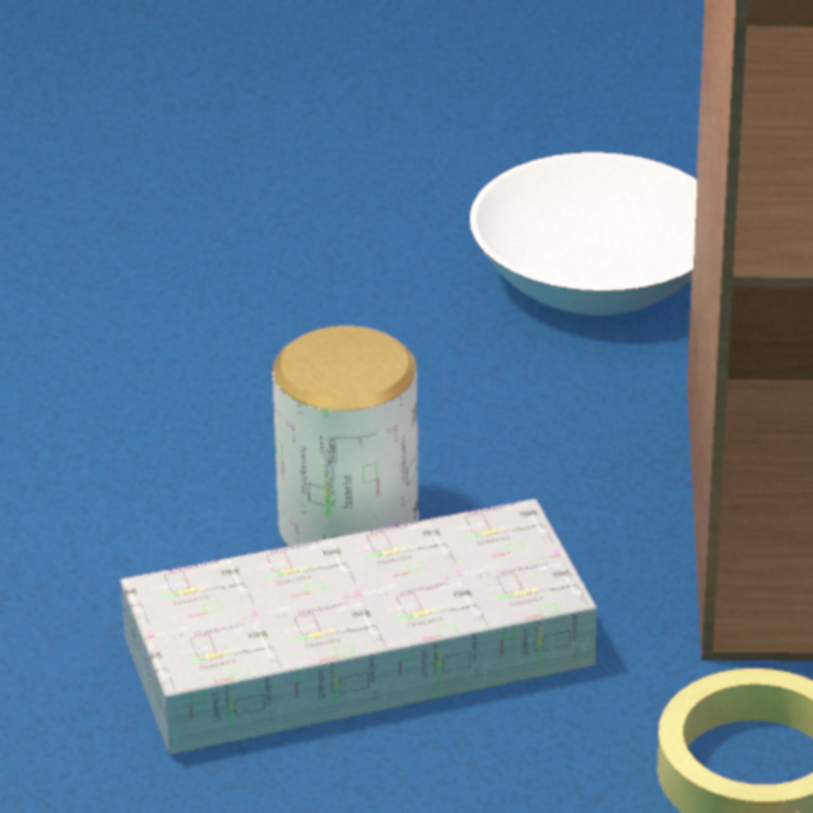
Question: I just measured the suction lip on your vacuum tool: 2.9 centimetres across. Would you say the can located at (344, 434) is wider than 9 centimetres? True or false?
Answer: False.

